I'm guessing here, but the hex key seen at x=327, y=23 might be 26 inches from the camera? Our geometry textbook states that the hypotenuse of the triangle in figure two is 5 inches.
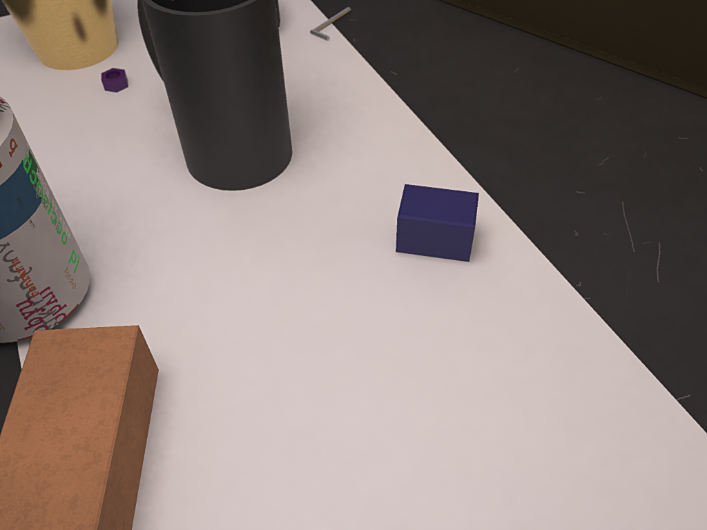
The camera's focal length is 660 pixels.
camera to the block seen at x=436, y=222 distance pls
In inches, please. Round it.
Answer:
13 inches
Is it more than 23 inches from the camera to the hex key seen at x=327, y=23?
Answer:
no
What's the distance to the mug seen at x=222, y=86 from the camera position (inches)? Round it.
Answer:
13 inches
